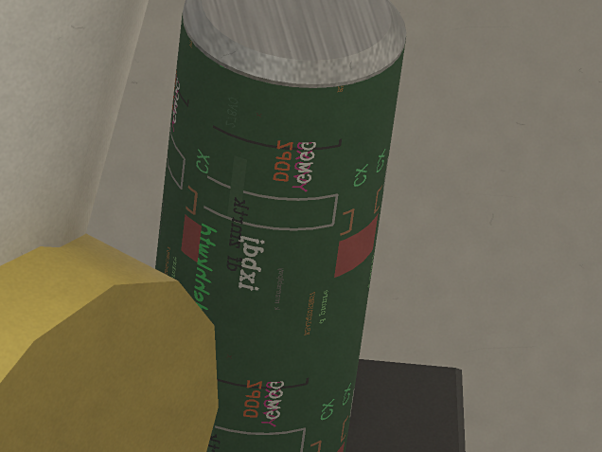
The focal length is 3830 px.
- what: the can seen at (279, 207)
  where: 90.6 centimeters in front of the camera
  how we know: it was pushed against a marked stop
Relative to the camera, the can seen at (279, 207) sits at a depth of 90.6 centimeters.
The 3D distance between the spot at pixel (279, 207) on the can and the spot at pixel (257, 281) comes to 2.2 centimeters.
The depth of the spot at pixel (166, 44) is 258.4 centimeters.
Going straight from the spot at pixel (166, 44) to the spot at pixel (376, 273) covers 27.9 centimeters.
